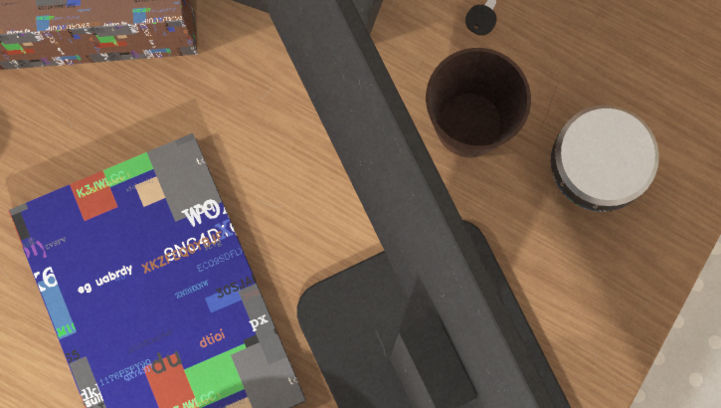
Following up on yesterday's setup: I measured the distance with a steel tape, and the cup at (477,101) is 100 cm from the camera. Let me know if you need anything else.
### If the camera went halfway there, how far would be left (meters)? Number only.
0.5

